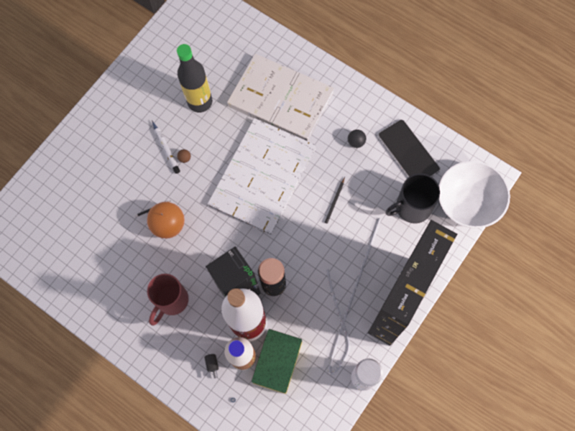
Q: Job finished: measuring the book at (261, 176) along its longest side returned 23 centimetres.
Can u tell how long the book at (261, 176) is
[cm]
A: 23 centimetres
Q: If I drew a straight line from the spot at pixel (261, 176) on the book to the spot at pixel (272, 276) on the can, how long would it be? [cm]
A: 28 centimetres
